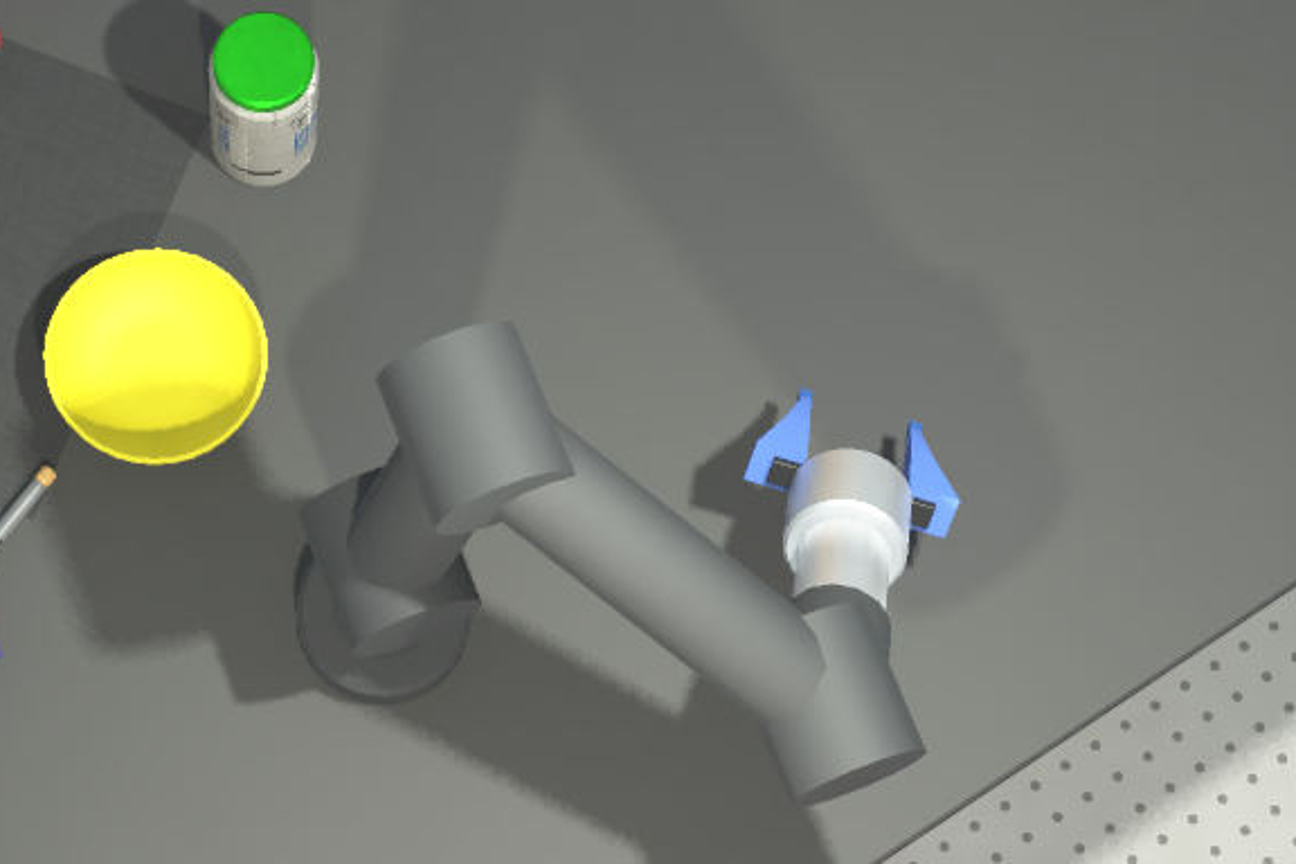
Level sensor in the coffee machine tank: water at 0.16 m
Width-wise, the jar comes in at 0.07 m.
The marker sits 2.8 m from the camera.
